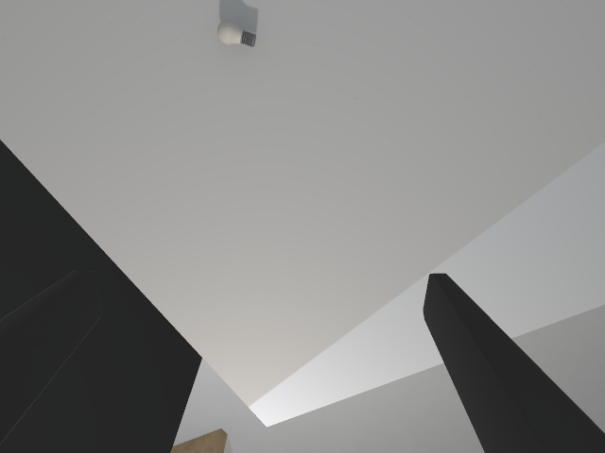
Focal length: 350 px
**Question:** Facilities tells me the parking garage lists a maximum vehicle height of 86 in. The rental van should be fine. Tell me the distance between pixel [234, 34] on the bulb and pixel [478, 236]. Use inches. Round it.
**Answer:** 14 in.

